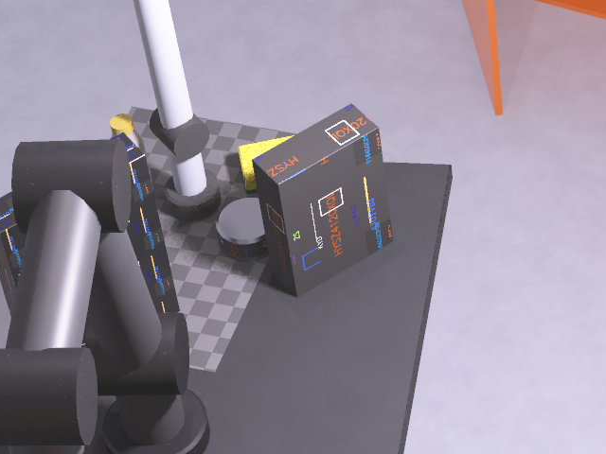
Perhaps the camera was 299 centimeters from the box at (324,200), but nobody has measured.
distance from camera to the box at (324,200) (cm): 314
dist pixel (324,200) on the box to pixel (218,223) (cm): 20
